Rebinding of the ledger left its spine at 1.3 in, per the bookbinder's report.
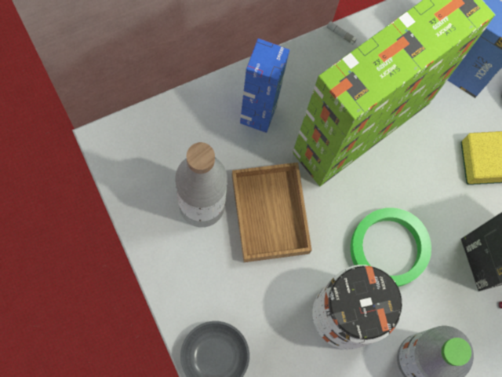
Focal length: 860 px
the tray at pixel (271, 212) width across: 3.5 in
